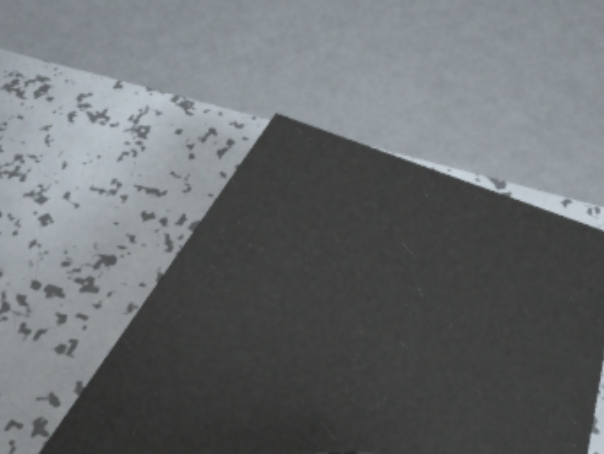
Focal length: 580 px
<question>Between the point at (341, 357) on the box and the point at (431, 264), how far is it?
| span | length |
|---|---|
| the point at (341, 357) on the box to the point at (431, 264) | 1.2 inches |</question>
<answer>1.2 inches</answer>
